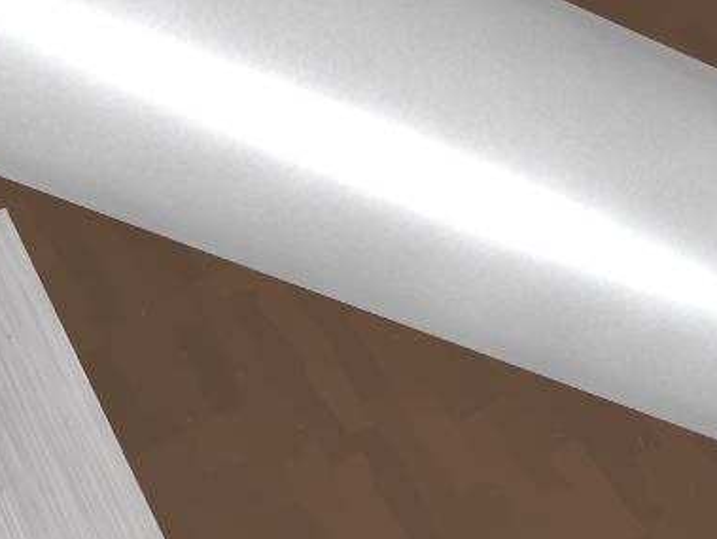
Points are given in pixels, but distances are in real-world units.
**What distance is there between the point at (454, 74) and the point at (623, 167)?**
31 millimeters

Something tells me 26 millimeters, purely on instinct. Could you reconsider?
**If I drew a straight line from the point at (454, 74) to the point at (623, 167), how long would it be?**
31 millimeters

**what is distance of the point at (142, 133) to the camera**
198 millimeters

